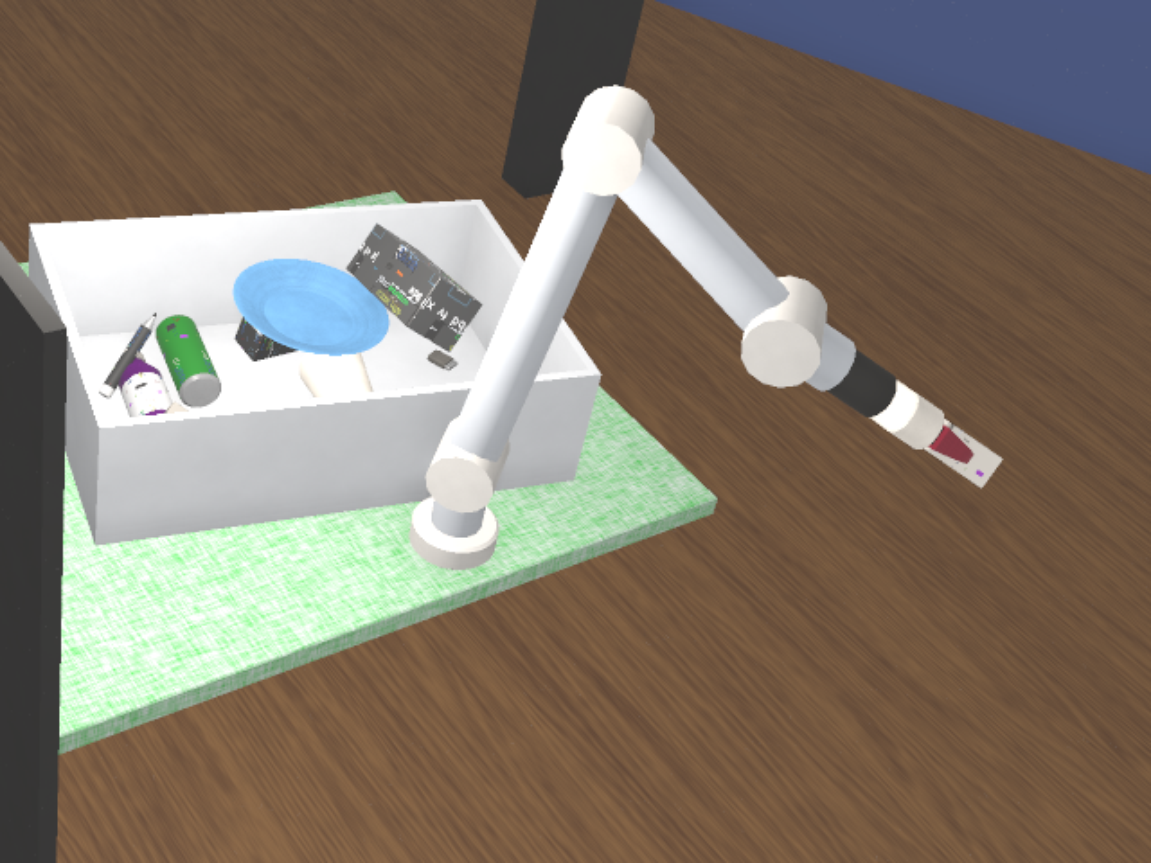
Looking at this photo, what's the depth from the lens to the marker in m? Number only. 2.09
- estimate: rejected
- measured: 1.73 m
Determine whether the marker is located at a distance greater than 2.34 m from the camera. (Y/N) N.
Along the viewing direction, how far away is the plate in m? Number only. 1.75
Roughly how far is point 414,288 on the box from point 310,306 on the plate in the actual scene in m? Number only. 0.13
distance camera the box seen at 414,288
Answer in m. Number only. 1.7
